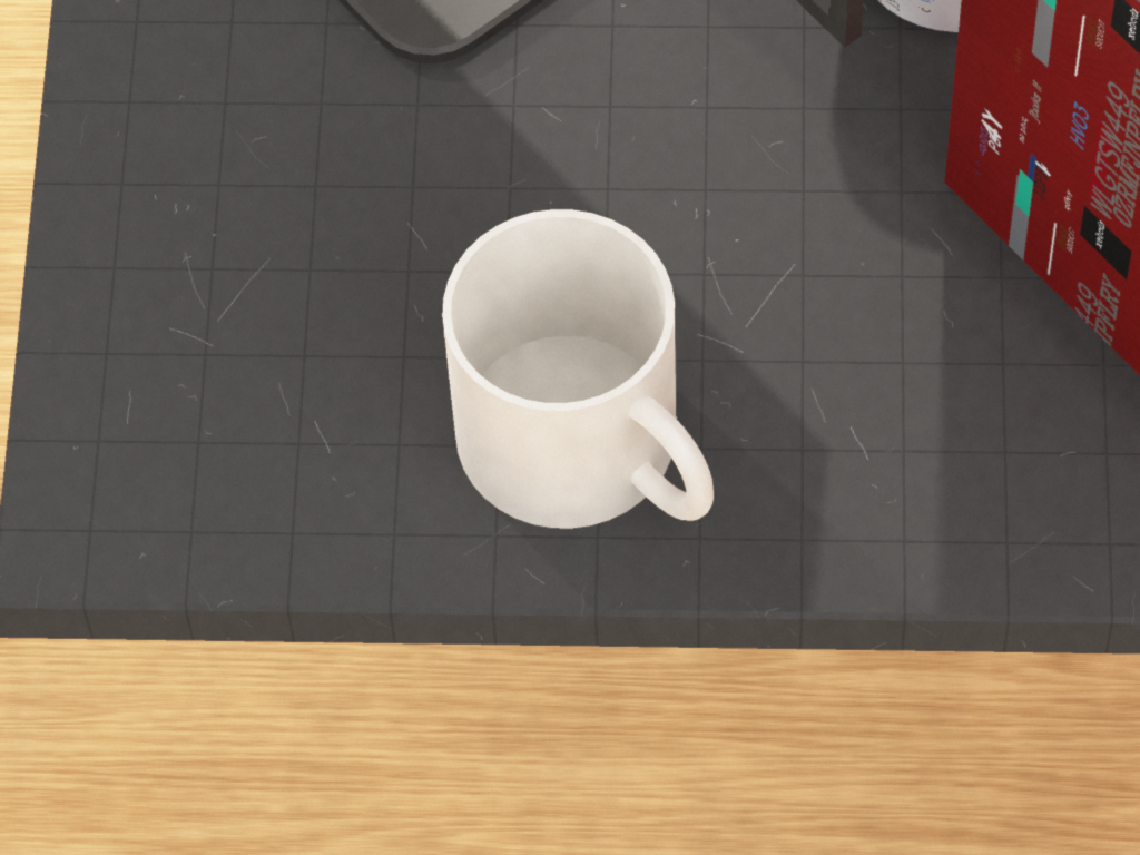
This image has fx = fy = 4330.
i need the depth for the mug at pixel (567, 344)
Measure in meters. 1.65
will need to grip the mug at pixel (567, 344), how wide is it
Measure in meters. 0.08
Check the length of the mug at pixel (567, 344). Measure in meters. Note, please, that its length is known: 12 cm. 0.12
